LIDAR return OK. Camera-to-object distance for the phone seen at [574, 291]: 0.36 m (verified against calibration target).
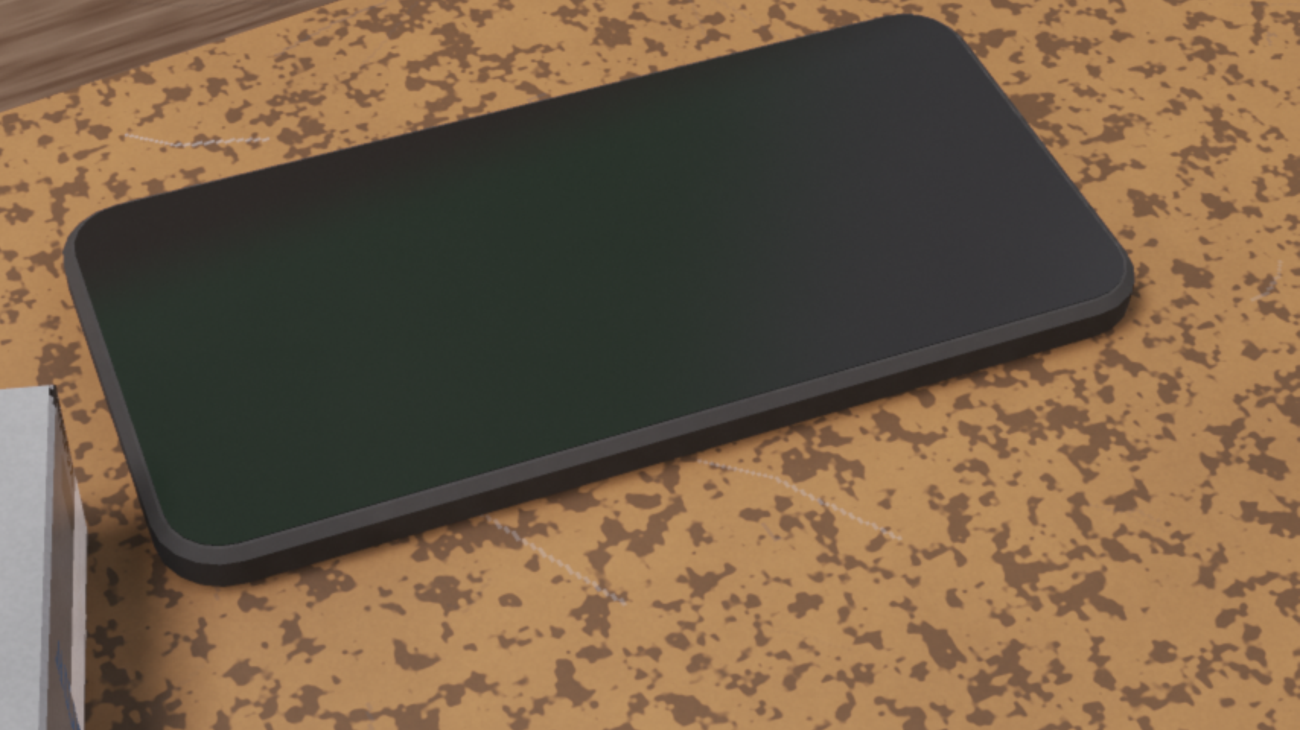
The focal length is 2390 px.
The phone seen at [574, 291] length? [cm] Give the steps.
Depth = 36.0 cm (as stated)
Edge pixels: (109, 414), (1043, 143)
Apparent size = √((1043 - 109)² + (414 - 143)²) = 973 px
True size = depth · apparent size / focal length = 36.0 · 973 / 2390 = 14.7 cm
